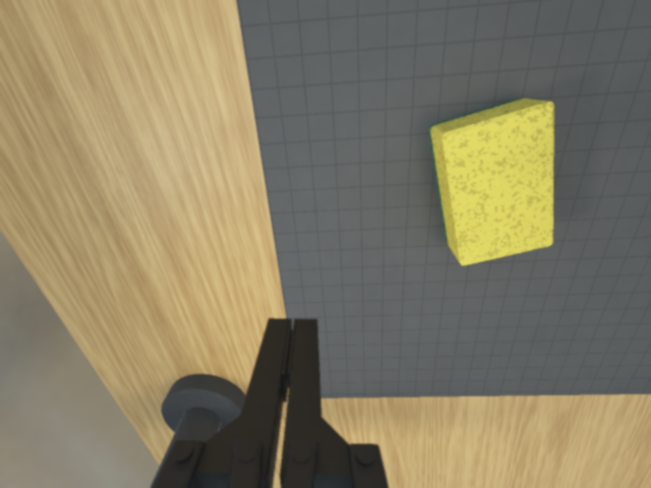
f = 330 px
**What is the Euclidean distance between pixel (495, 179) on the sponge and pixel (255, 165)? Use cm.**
16.3 centimetres

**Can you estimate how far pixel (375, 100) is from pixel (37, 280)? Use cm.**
33.4 centimetres

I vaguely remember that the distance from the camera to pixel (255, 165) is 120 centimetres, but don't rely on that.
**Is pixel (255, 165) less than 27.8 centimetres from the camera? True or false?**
true

